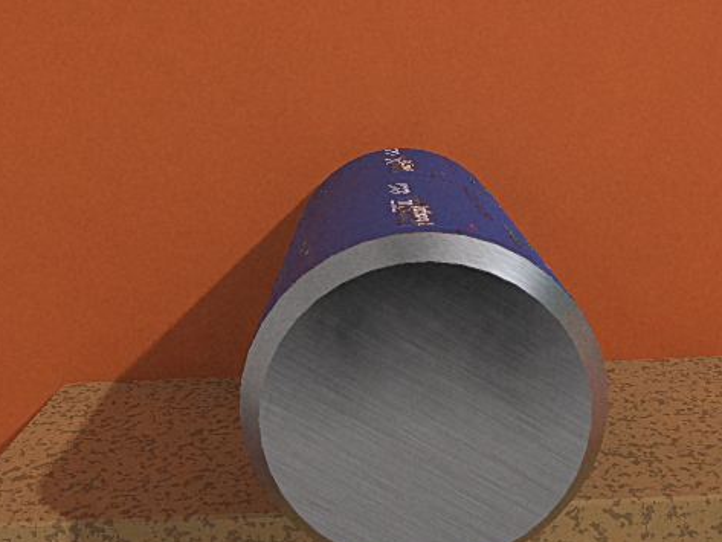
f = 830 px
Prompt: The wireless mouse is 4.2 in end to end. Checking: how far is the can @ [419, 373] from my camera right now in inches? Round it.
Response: 6

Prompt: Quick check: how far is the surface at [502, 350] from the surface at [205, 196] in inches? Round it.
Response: 6

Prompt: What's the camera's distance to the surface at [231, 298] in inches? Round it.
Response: 11

